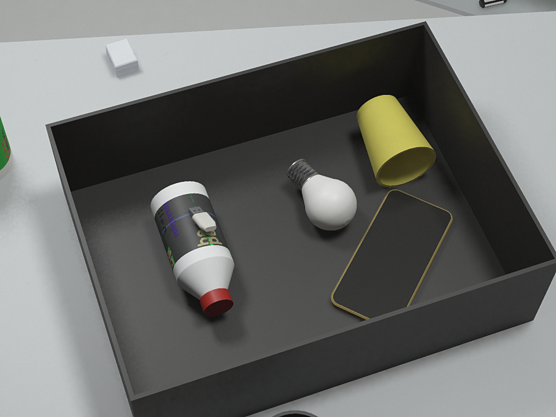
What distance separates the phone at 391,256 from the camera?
112.7 cm.

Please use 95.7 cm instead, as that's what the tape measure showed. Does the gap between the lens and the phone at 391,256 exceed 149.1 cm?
No.

